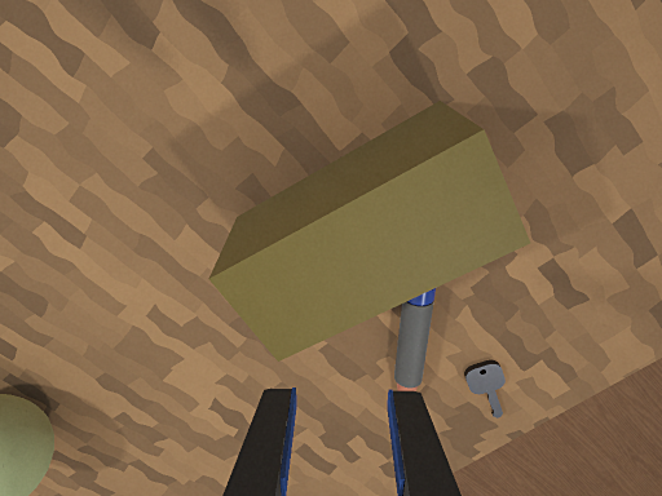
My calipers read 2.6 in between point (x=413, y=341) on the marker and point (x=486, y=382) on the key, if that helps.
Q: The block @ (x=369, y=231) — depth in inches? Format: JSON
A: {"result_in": 5.9}
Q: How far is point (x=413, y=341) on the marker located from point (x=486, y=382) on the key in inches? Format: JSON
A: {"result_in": 2.6}
